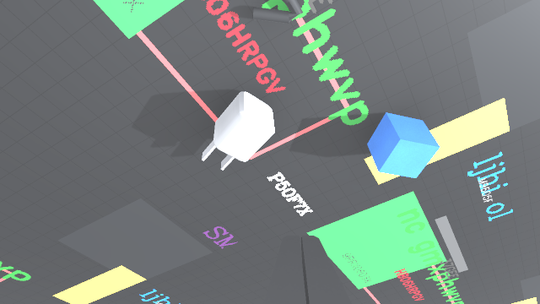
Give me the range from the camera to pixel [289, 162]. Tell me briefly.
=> About 22.2 centimetres from the camera.
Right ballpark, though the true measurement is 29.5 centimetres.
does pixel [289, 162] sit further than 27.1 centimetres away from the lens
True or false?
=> True.
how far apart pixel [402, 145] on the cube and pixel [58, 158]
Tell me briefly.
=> Straight line: 26.3 centimetres.
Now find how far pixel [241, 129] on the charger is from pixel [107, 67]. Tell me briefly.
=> It comes to 9.7 centimetres.
